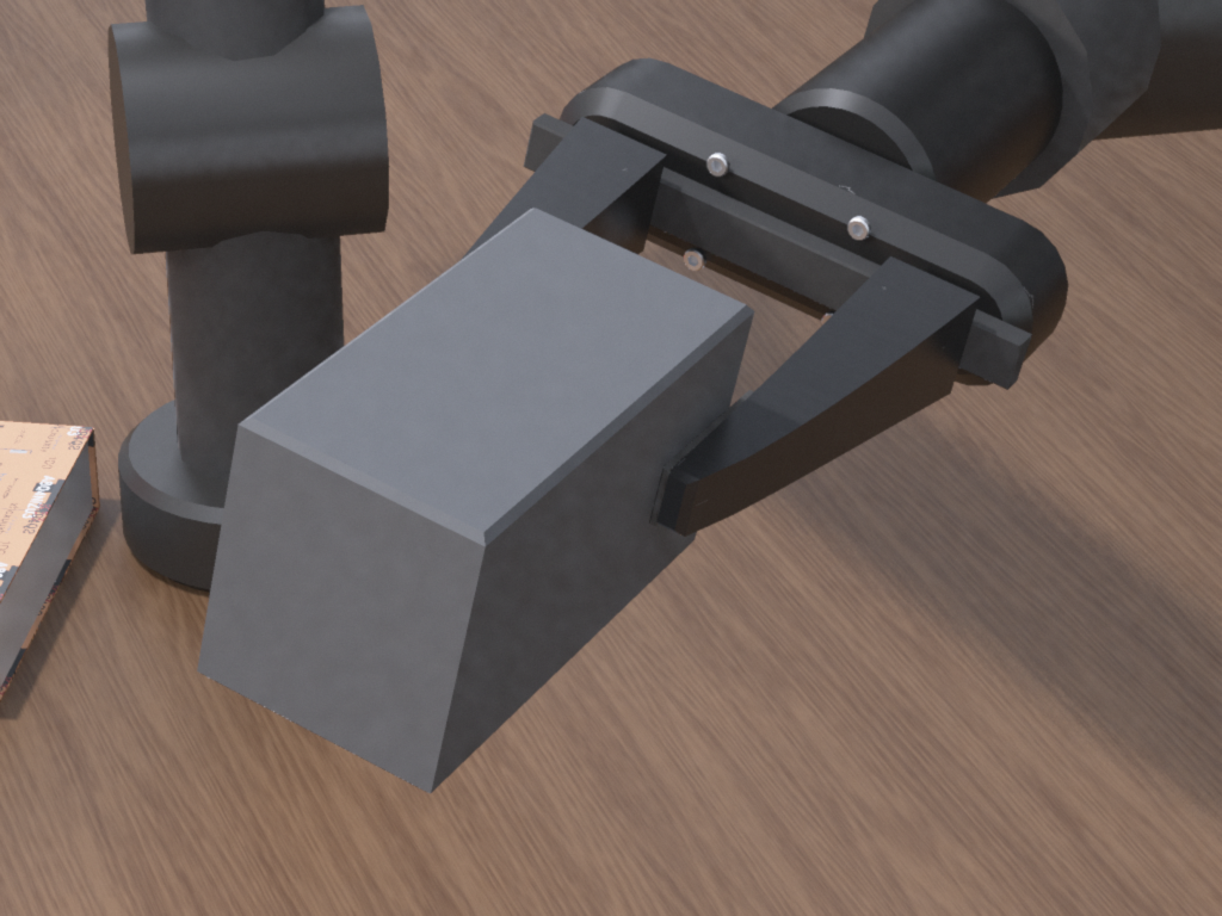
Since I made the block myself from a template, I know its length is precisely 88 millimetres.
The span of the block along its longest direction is 88 millimetres.
